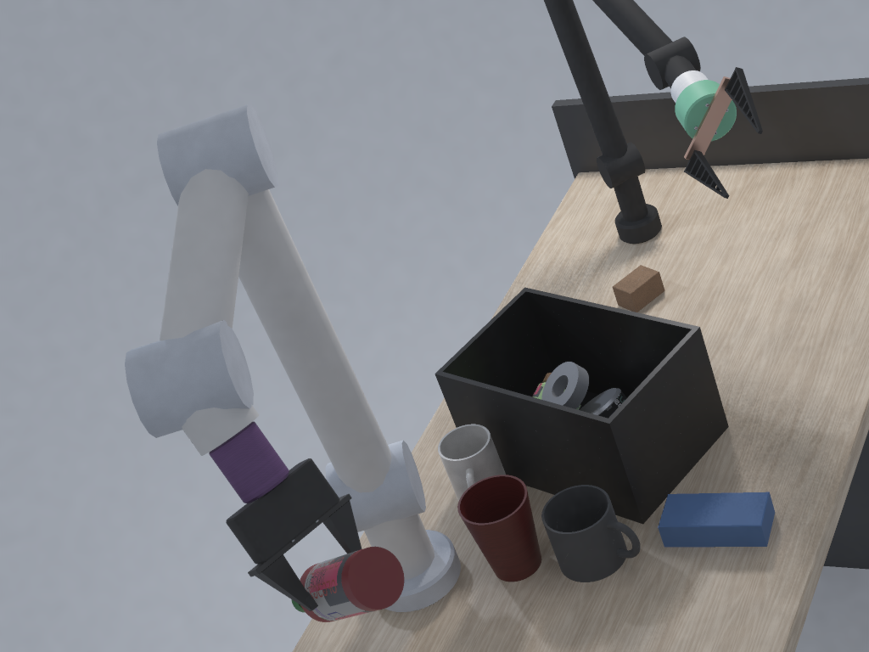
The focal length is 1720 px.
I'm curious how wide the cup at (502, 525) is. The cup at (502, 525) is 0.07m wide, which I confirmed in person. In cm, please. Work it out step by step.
Actual size = 7.0 cm (your figure)
Answer: 7.0 cm
